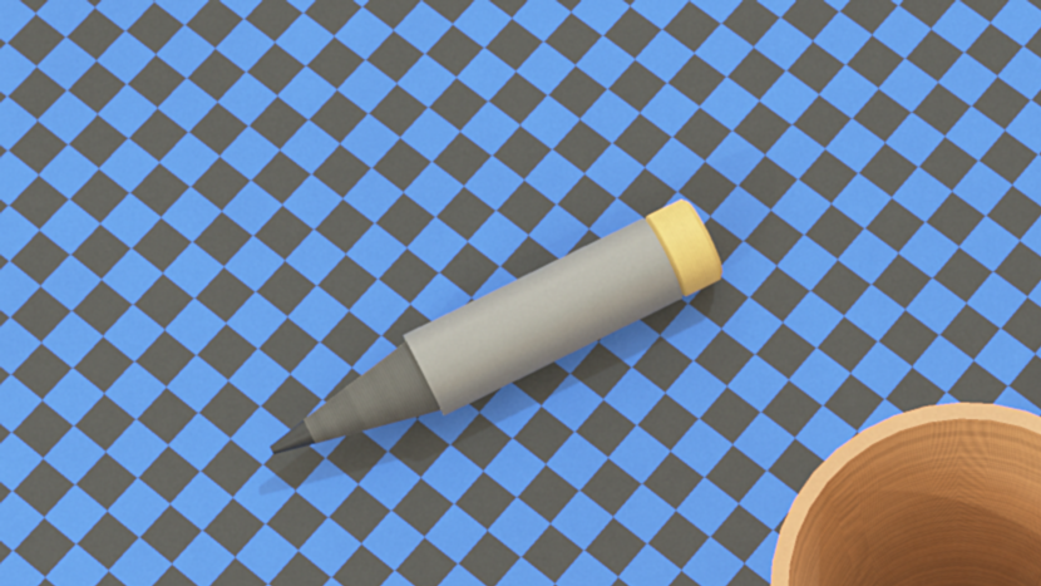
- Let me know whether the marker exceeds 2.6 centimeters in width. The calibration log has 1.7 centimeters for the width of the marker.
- No.
